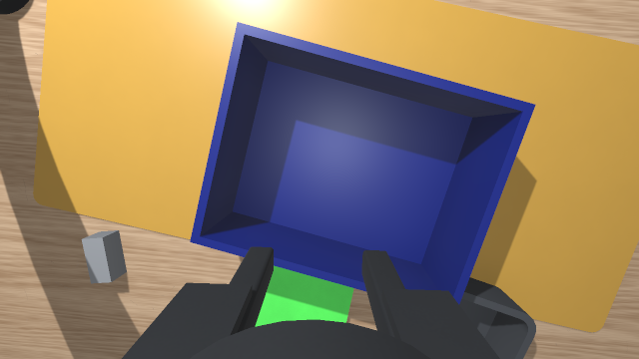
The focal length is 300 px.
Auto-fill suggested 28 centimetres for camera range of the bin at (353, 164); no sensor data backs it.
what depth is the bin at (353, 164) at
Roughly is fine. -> about 33 centimetres
